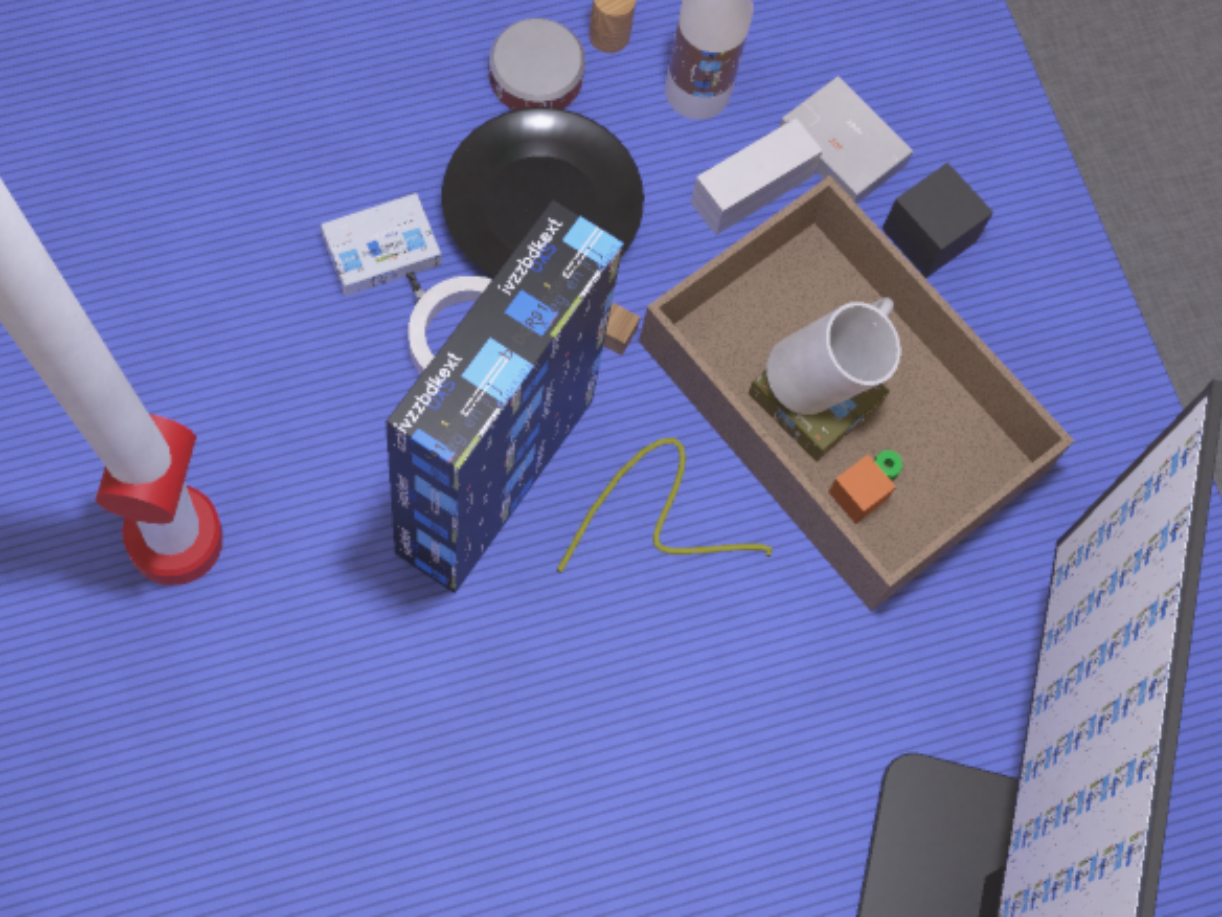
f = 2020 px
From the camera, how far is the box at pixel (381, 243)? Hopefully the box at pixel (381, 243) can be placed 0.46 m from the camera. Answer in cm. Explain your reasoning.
Real size ~ 8.8 cm
Endpoints: (333, 260), (430, 228)
Apparent size = sqrt((430 - 333)**2 + (260 - 228)**2) = 102 px
Depth = focal length * real size / apparent size = 2020 * 8.8 / 102 = 174.3 cm
